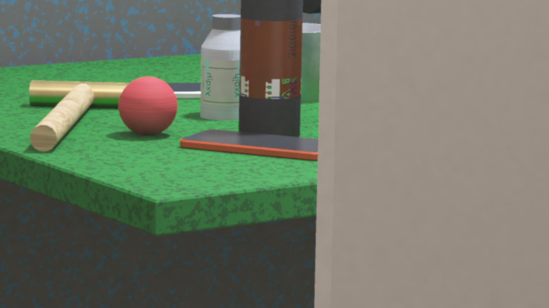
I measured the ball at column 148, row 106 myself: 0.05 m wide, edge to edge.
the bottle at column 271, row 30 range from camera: 1.77 m
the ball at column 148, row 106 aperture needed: 0.05 m
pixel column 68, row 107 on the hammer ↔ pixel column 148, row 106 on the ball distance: 0.08 m
